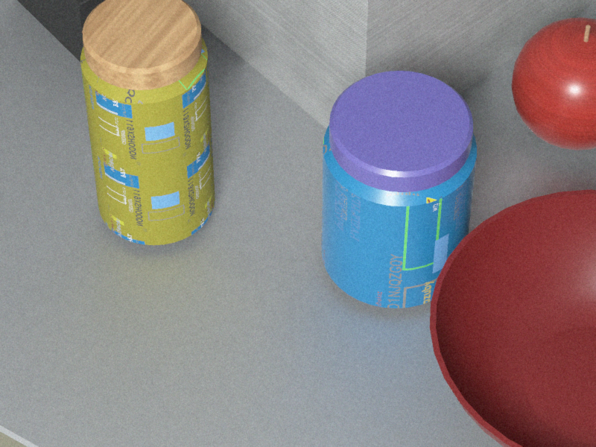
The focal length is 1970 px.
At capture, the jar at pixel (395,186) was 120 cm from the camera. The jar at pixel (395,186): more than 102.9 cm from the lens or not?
Yes
